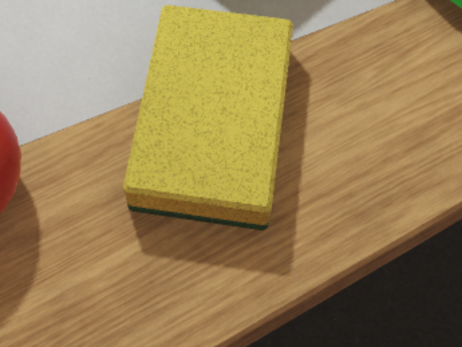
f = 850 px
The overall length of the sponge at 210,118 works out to 10.1 centimetres.
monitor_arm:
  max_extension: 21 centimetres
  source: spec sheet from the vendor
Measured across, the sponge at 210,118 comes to 6.3 centimetres.
